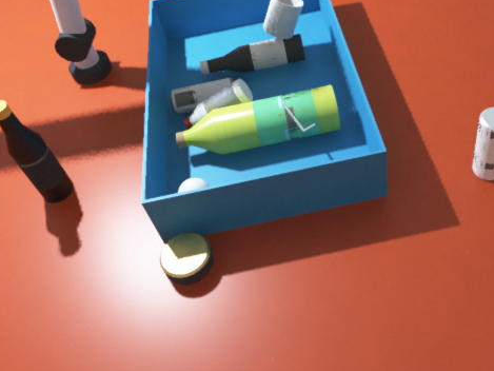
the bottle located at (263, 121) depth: 1032 mm
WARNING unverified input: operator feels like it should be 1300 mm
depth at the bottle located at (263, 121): 1032 mm
